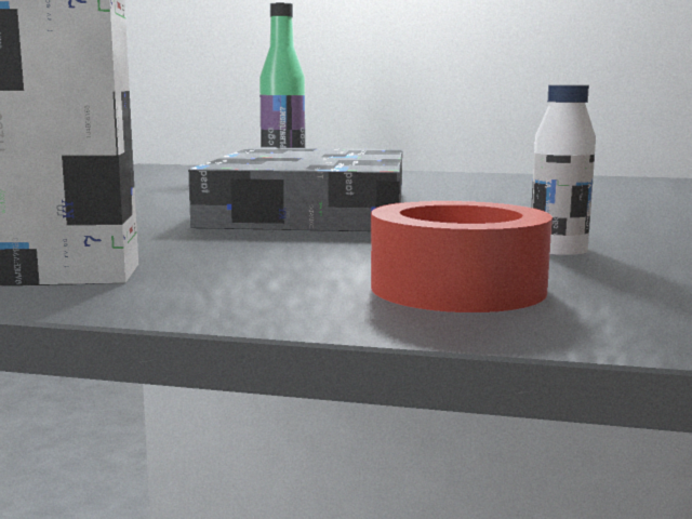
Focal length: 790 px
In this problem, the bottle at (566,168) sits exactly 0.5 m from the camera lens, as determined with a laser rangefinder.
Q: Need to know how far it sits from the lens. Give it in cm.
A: 50 centimeters
